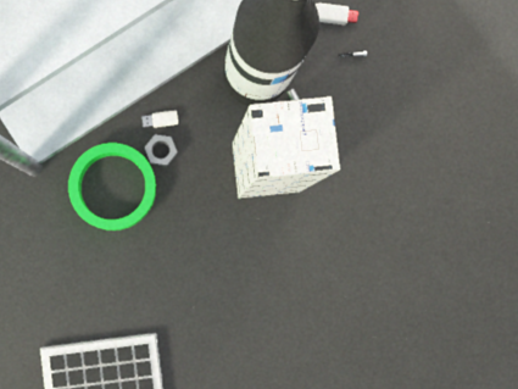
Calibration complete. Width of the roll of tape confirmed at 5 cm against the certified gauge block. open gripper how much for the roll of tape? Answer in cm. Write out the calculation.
Real span = 5.0 cm, as given
No estimate is needed, so the answer is 5.0 cm.
